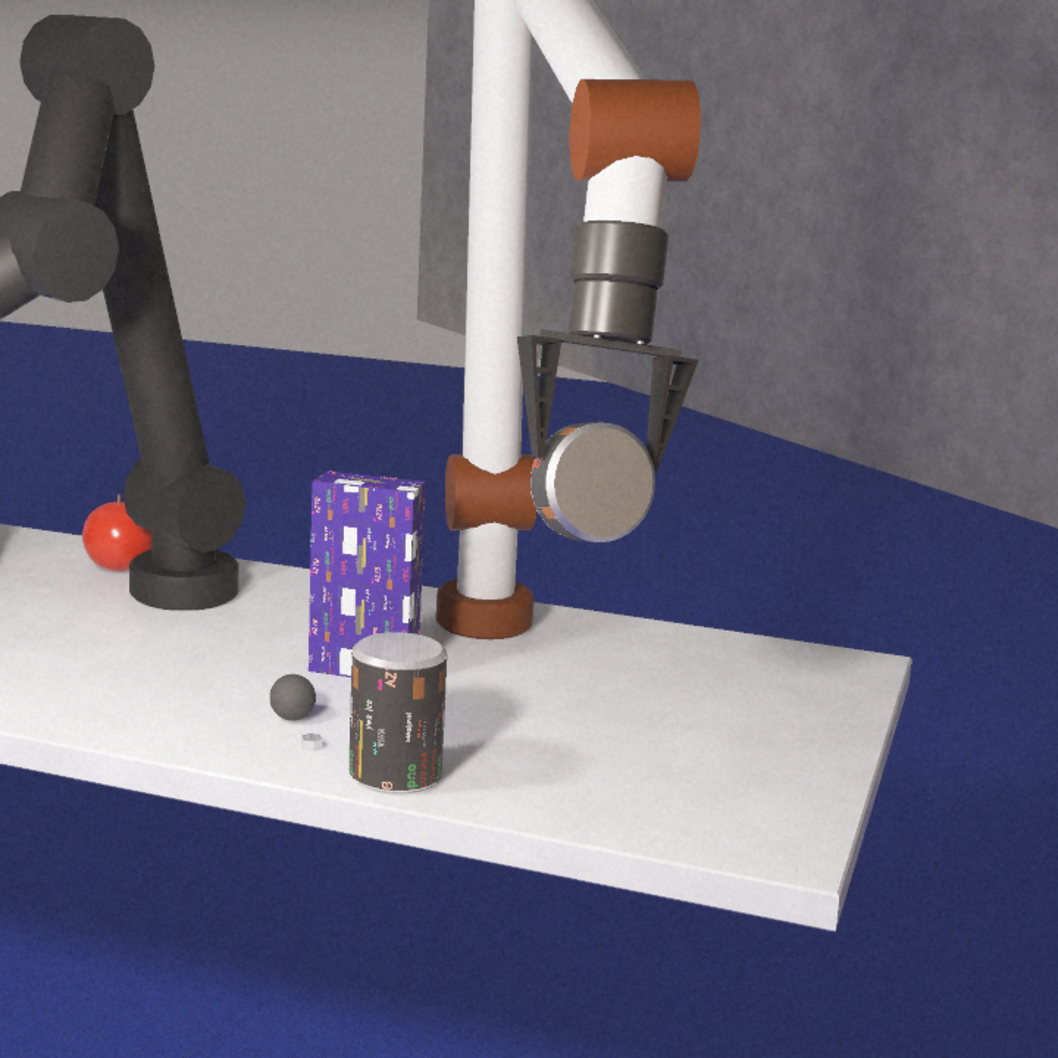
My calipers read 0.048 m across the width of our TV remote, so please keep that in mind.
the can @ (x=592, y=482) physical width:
0.09 m
